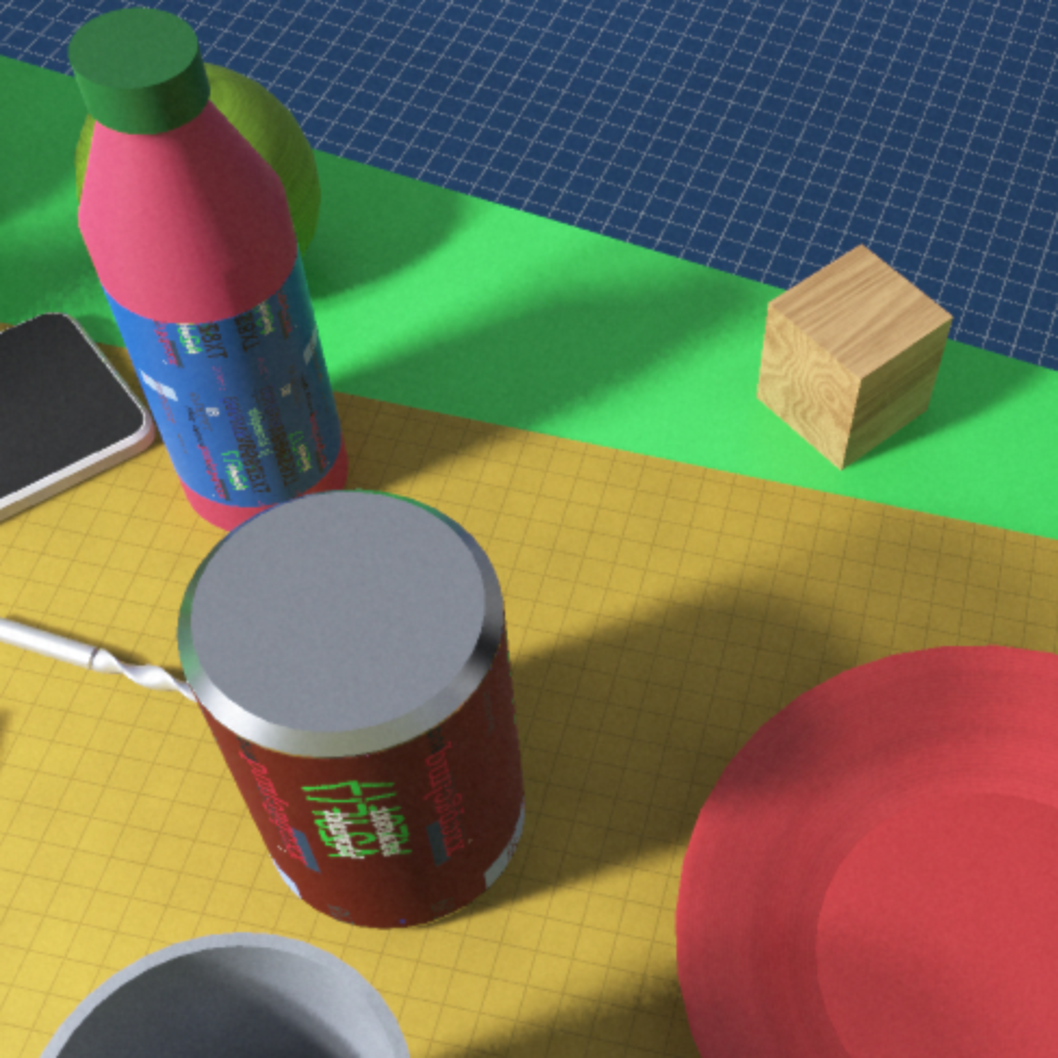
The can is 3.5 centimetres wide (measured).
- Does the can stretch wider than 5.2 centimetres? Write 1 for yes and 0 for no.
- 0
